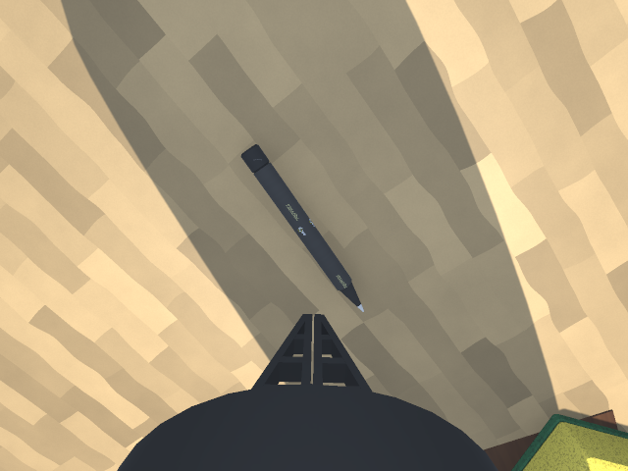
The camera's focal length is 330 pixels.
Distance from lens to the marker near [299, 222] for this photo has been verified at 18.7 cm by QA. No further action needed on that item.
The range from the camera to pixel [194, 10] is 16.3 cm.
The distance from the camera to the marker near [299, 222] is 18.7 cm.
